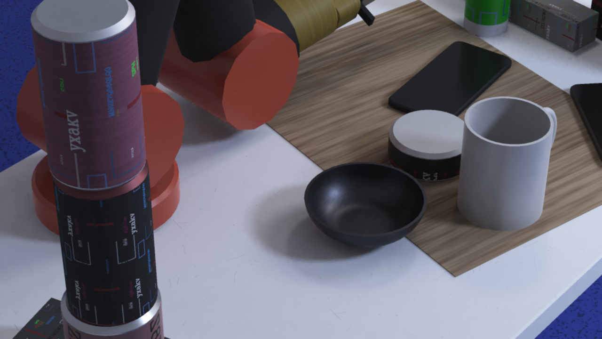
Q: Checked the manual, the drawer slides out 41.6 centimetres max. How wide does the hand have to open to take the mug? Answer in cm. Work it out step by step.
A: Depth: about 131.0 cm
Edges: (461, 157), (547, 169)
Span in the image = sqrt((547 - 461)^2 + (169 - 157)^2) = 87 px
Focal length: about 1400 px
True span = depth * span in the image / focal length = 131.0 * 87 / 1400 = 8.1 cm
